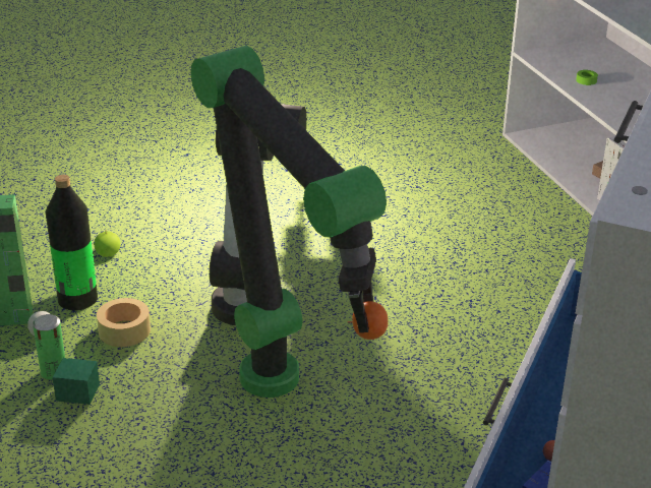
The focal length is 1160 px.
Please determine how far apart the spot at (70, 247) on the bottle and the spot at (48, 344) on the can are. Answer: About 0.25 meters.
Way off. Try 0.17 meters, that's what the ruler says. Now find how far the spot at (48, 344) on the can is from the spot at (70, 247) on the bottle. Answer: 0.17 meters.
